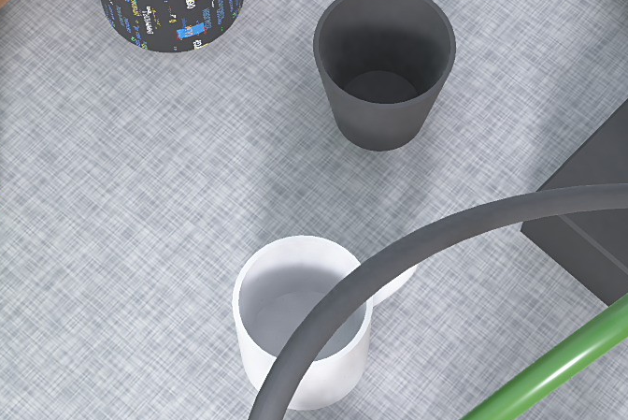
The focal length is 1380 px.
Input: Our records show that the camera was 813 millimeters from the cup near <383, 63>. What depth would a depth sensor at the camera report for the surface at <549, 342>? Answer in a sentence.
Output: The depth of the surface at <549, 342> is 757 millimeters.
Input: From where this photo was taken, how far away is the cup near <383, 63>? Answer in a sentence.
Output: Measured from the camera, the cup near <383, 63> is 813 millimeters away.
